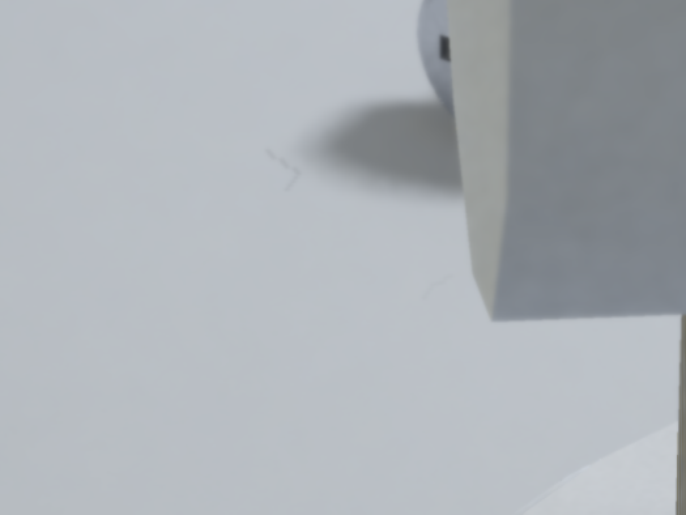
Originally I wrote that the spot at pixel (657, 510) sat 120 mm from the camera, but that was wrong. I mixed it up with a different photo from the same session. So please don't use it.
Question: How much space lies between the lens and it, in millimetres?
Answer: 300 mm

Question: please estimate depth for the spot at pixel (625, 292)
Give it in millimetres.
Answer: 207 mm

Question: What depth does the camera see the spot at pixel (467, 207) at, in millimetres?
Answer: 235 mm

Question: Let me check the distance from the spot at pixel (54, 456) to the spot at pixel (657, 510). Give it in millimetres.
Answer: 85 mm

